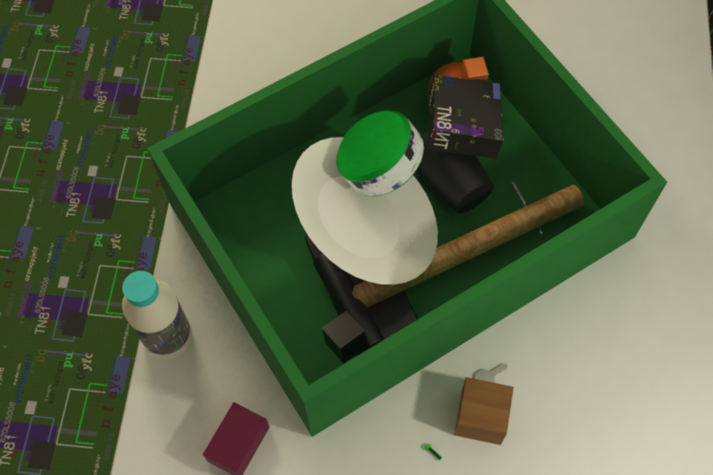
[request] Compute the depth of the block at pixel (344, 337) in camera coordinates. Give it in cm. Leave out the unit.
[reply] 86.6
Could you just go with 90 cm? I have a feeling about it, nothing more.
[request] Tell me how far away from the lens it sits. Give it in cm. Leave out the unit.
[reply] 86.6
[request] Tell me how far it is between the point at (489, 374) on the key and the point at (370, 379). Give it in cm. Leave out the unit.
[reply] 13.7
